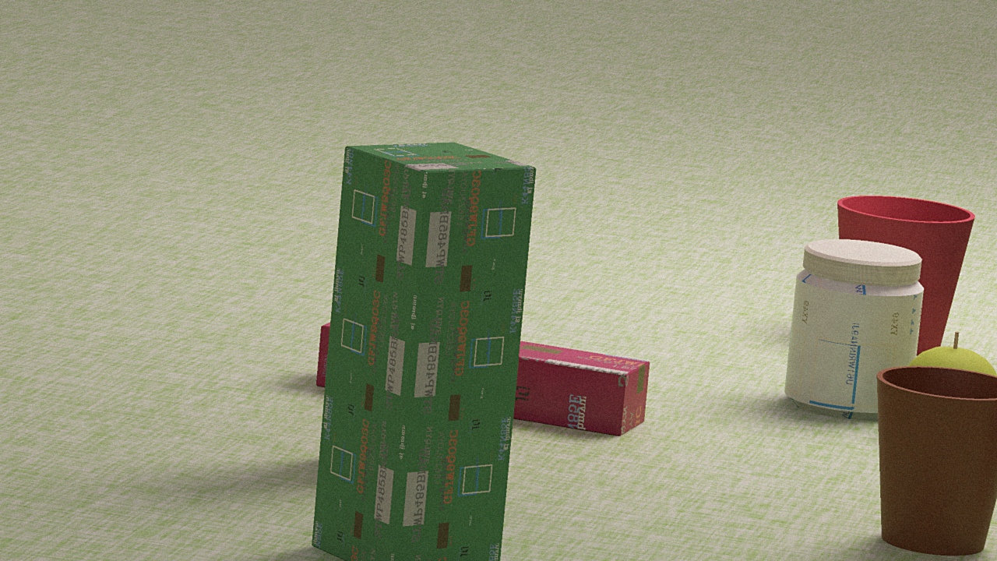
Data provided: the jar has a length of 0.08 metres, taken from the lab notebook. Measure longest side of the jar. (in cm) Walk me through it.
True span = 8.0 cm, as given
So the length is 8.0 cm.
